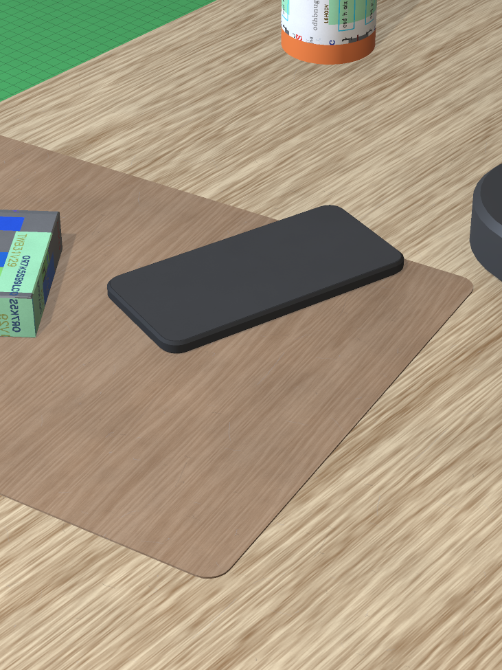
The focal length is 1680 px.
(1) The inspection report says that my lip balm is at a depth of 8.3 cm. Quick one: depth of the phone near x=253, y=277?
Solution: Around 93.6 cm
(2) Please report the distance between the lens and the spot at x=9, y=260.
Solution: Around 91.8 cm
